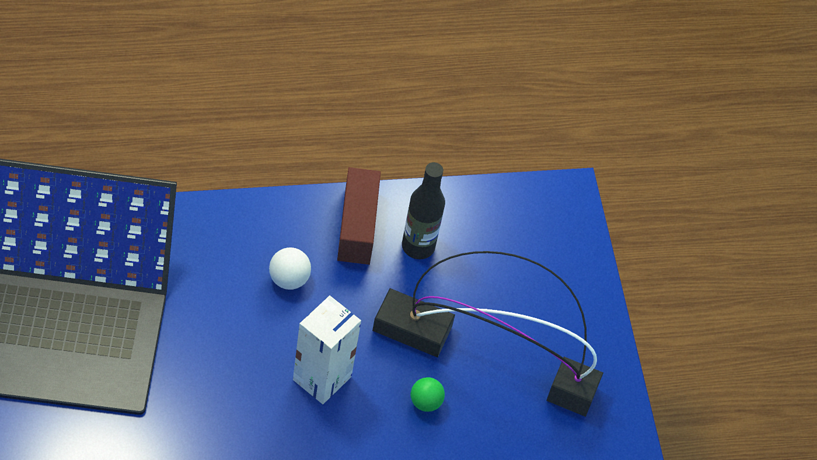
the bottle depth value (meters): 3.18
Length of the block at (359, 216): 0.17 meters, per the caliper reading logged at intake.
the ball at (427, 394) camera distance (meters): 3.14
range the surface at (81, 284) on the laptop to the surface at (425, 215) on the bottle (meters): 0.6
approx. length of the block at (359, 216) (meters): 0.17
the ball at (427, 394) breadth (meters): 0.06
